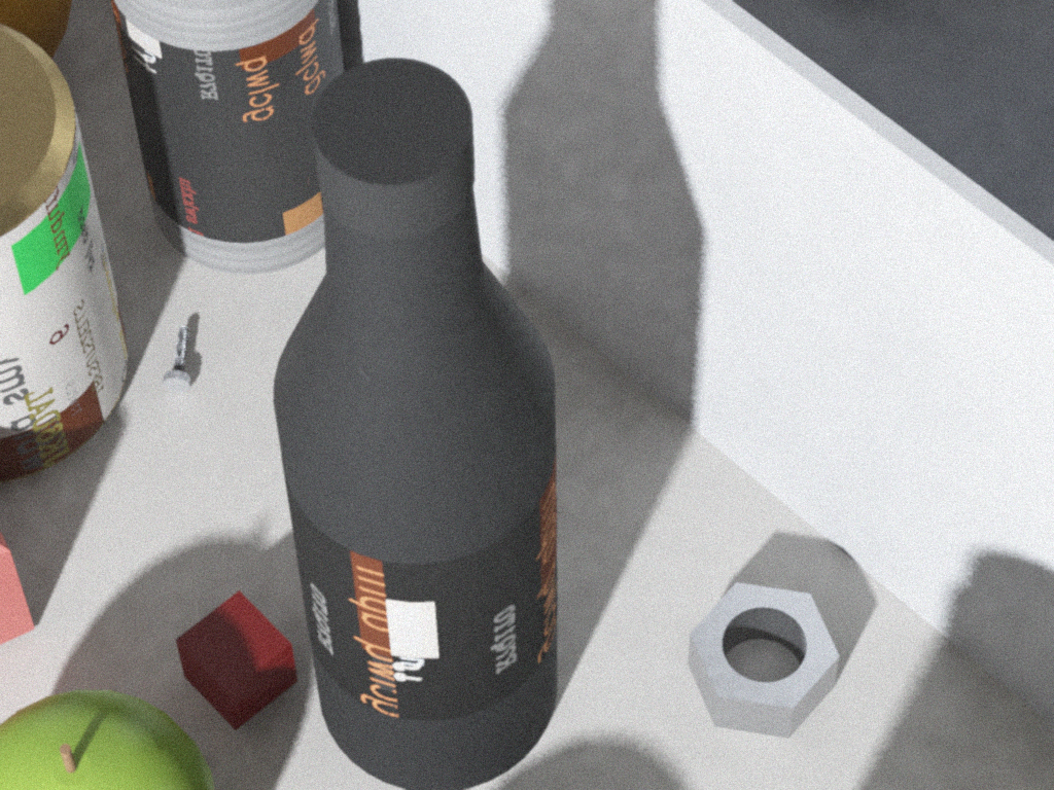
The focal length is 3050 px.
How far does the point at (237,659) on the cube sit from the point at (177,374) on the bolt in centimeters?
9.5cm
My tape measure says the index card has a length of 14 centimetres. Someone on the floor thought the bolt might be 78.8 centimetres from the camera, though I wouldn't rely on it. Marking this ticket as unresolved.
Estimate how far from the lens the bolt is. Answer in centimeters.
80.5cm
